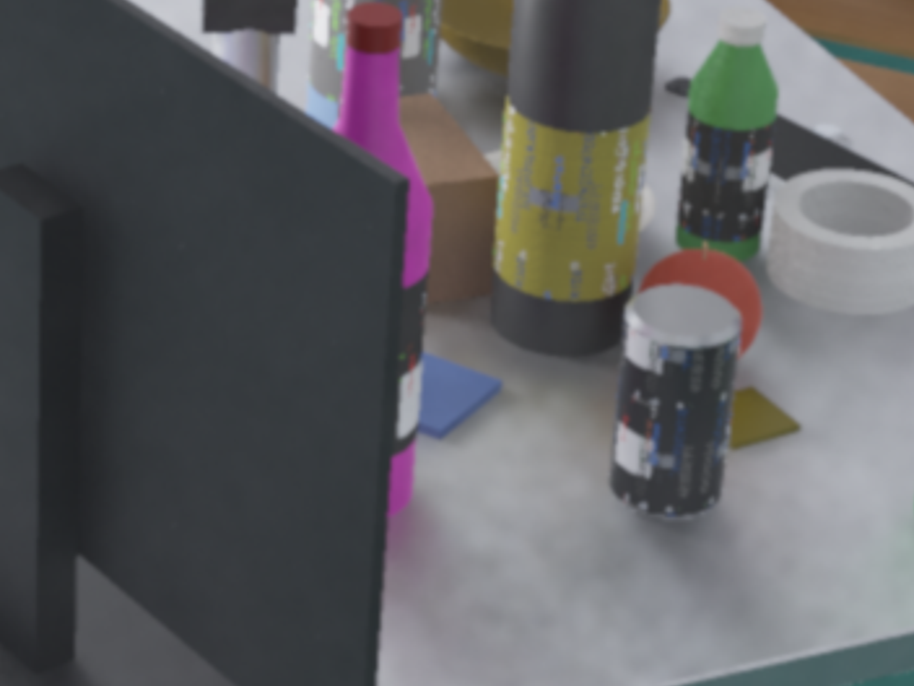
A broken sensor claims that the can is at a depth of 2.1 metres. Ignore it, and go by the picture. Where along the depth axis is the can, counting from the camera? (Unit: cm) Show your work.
Physical span ≈ 6.3 cm
Endpoints: (619, 397), (730, 408)
Span in pixels = √((730 − 619)² + (408 − 397)²) = 112 px
Focal length ≈ 3560 px
Depth = focal length × physical span / span in pixels = 3560 × 6.3 / 112 = 200.2 cm
